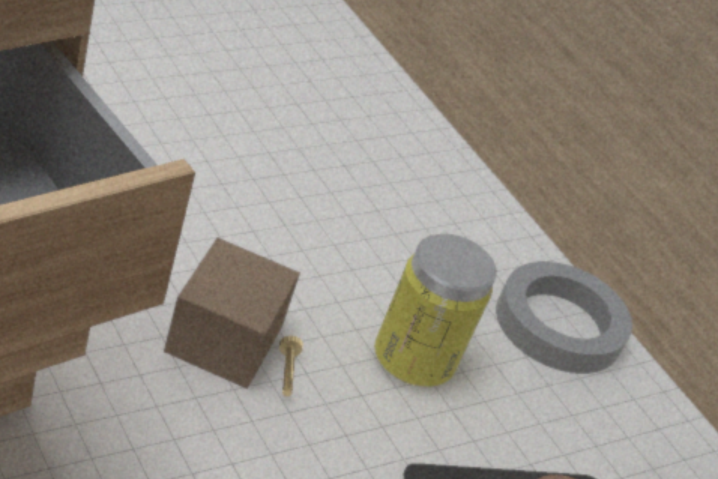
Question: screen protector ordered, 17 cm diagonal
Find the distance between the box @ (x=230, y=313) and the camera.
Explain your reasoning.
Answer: True size: about 8.0 cm
Endpoints: (182, 290), (278, 333)
Size in pixels = sqrt((278 - 182)^2 + (333 - 290)^2) = 105 px
Focal length: about 1320 px
Distance from the camera = focal length * true size / size in pixels = 1320 * 8.0 / 105 = 100.6 cm
